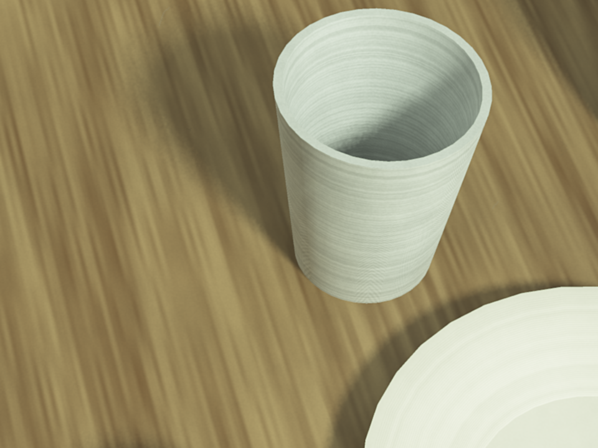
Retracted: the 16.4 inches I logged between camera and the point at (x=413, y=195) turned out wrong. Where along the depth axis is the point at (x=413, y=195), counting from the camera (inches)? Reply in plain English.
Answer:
It's 22.7 inches away.
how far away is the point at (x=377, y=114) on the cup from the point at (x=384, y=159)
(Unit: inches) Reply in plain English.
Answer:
Just about 0.8 inches.
